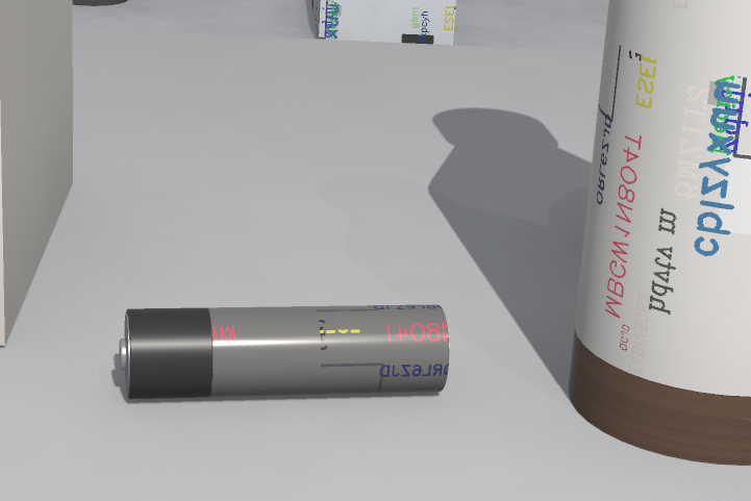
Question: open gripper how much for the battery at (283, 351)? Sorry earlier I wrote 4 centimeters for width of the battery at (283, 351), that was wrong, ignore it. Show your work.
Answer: Distance from the camera ≈ 37.0 cm
Edge pixels: (283, 306), (284, 395)
Size in pixels = sqrt((284 - 283)^2 + (395 - 306)^2) = 89 px
Focal length ≈ 1820 px
Physical size = distance from the camera * size in pixels / focal length = 37.0 * 89 / 1820 = 1.8 cm
